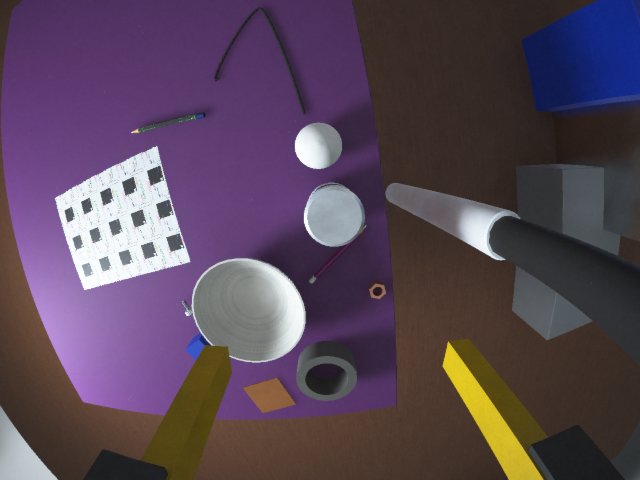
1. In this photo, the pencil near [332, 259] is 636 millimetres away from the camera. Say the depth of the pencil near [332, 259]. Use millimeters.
636 millimeters.
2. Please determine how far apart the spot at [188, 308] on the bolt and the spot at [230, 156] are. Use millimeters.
372 millimeters.
